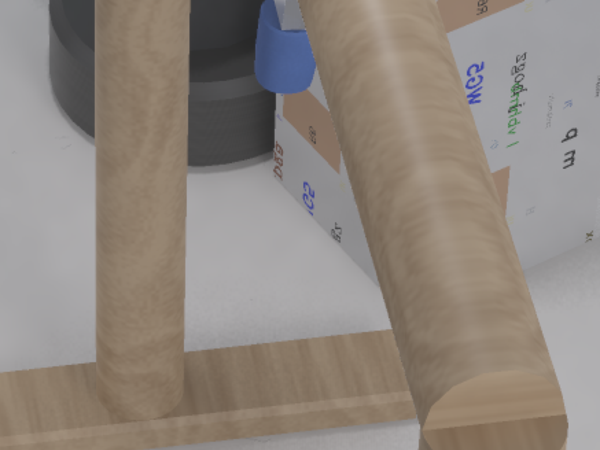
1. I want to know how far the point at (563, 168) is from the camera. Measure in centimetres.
It's roughly 130.4 centimeters from the lens.
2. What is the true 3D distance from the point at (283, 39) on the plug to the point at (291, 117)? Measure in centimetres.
roughly 40.2 centimeters
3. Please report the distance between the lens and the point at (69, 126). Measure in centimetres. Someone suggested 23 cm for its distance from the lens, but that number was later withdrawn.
Roughly 136.7 centimeters.
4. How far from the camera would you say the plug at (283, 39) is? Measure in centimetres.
It's roughly 92.5 centimeters from the lens.
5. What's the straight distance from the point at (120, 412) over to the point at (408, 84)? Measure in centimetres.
roughly 47.7 centimeters
